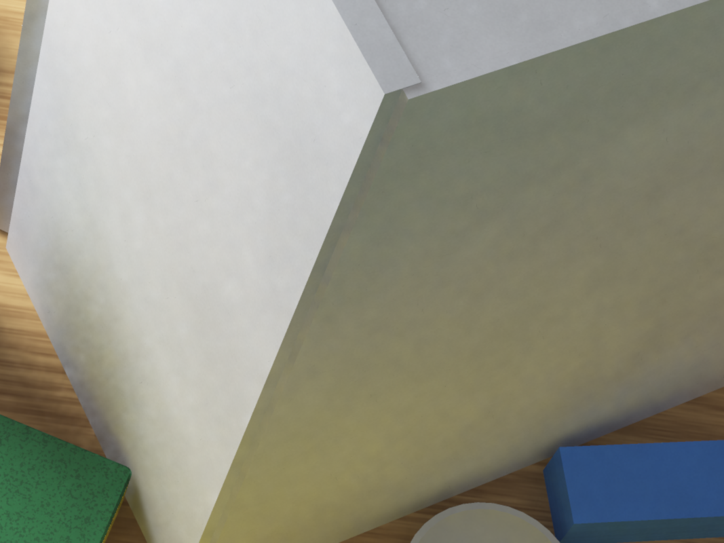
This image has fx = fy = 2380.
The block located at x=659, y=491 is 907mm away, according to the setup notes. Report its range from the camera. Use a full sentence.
Seen from the camera, the block located at x=659, y=491 lies at a depth of 907mm.
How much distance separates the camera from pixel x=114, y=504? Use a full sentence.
In camera coordinates, pixel x=114, y=504 has a depth of 853mm.
